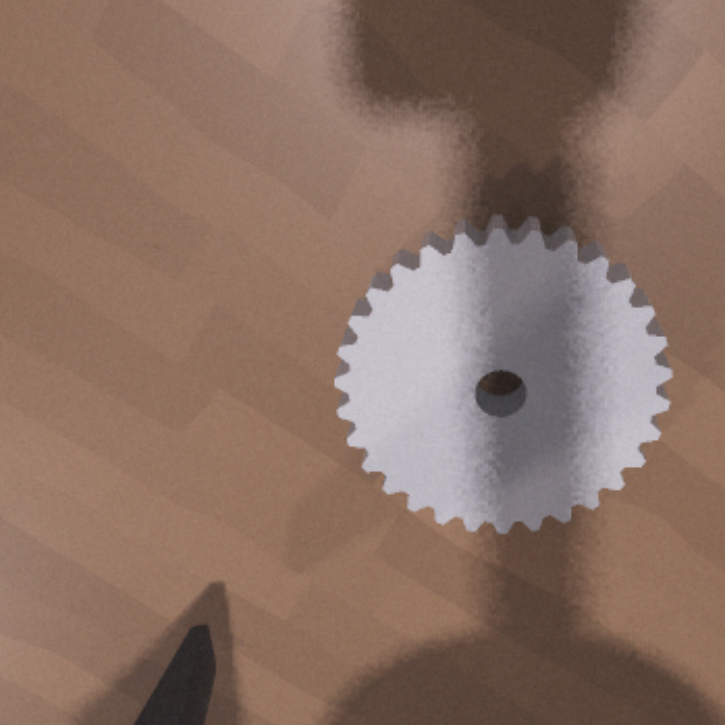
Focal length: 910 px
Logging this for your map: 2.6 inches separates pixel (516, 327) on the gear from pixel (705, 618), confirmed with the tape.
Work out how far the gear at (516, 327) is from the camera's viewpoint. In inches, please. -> Depth: 5 inches.
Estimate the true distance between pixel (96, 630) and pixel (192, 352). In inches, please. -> It comes to 2.4 inches.
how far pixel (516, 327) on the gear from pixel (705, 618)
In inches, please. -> It's 2.6 inches, as stated.
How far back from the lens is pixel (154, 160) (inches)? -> 5.2 inches.
